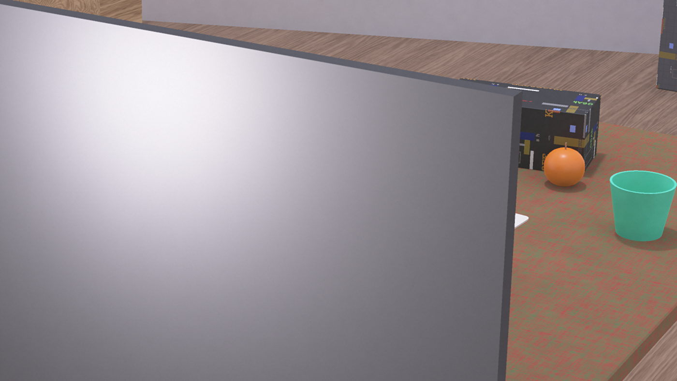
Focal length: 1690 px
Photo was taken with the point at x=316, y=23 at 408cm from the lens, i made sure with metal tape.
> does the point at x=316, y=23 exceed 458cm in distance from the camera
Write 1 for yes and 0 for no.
0
